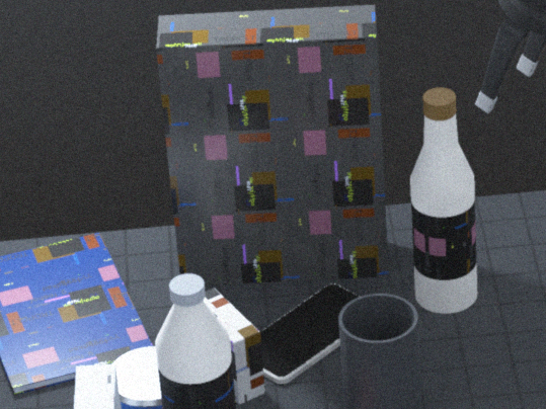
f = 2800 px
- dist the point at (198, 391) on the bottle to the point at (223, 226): 0.3 m
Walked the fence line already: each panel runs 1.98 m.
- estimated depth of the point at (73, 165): 3.15 m
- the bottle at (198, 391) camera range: 2.44 m
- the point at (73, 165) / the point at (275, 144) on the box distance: 0.55 m
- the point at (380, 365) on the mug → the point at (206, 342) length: 0.17 m
